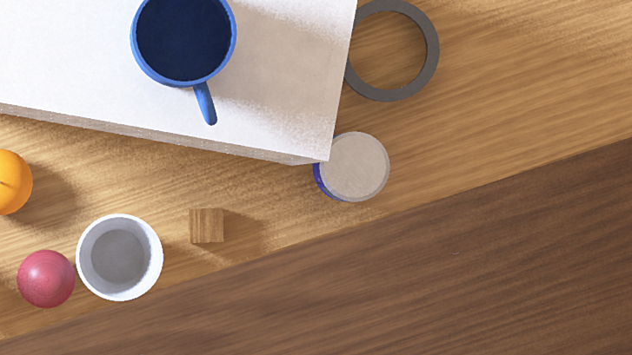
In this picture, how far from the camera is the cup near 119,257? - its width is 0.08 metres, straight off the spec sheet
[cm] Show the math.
Real span ~ 8.0 cm (given)
Endpoints: (76, 257), (162, 257)
Apparent span = 162 - 76 = 86 px
Focal length ~ 4990 px
Distance = focal length * real span / apparent span = 4990 * 8.0 / 86 = 464.2 cm
